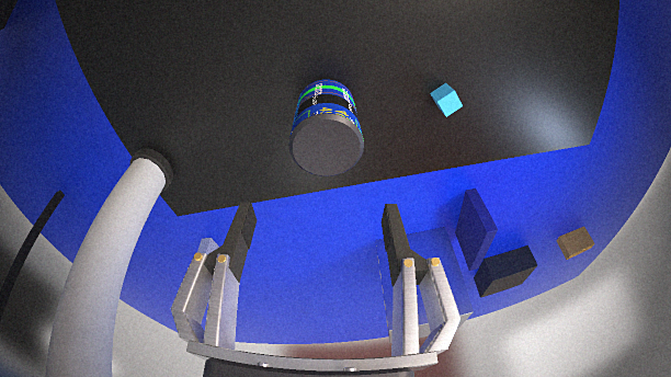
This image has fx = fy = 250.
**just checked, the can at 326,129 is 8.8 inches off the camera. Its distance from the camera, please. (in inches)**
Depth: 8.8 inches.

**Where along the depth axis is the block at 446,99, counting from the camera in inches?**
That's 11.2 inches.

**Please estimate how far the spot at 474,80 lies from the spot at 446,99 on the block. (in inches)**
Straight line: 2.5 inches.

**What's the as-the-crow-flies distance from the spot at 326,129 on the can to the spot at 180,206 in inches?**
15.3 inches

